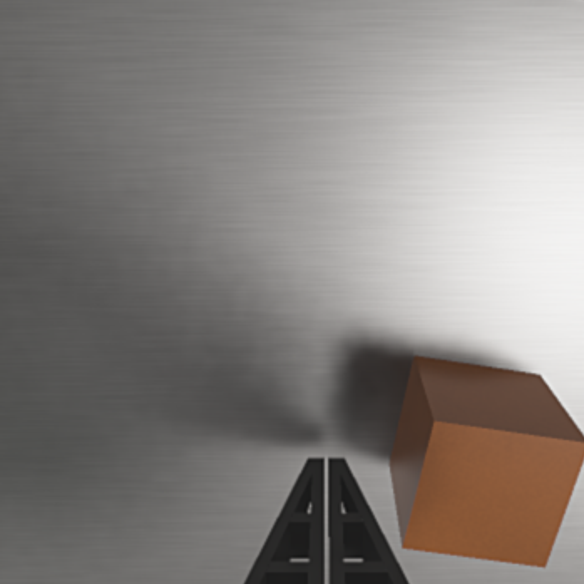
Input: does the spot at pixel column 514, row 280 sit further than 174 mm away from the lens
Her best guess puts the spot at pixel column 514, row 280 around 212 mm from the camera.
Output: Nope.
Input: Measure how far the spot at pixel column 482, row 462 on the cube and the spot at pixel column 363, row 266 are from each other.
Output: 46 mm
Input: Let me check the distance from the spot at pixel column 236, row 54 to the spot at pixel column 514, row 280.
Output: About 71 mm, straight-line.
